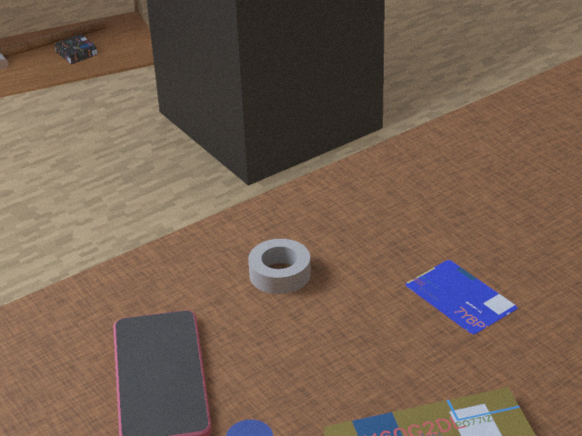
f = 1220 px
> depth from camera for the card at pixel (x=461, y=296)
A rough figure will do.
Approximately 106 cm.
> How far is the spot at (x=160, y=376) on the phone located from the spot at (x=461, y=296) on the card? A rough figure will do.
Just about 27 cm.
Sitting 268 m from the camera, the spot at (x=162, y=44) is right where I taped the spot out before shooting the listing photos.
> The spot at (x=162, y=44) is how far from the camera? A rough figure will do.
It looks closer to 268 cm, so I'd double-check that 268 m.
